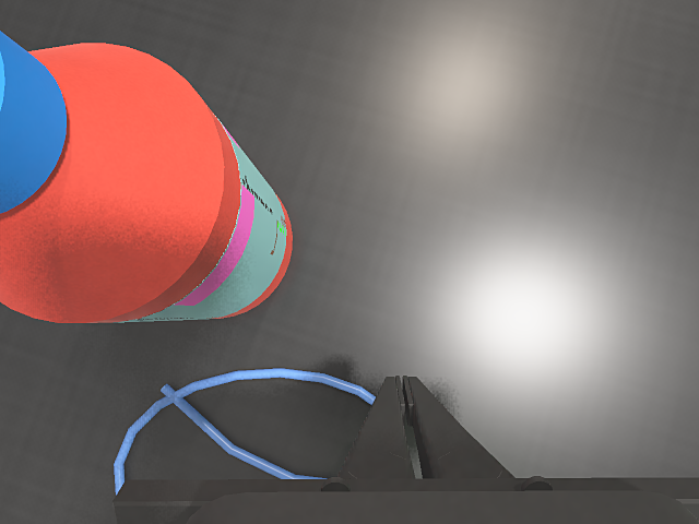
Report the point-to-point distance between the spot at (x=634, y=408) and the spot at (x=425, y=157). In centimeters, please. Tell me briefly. I'd say 13 centimeters.
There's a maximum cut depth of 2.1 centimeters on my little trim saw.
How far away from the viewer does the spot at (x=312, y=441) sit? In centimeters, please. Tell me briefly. The depth is 18.7 centimeters.
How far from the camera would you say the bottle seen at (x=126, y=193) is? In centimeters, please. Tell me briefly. That's 8.7 centimeters.
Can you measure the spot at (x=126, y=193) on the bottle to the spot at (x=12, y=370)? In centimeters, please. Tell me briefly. I get 15.8 centimeters.
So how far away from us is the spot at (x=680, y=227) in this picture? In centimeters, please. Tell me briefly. Somewhere near 19.1 centimeters.
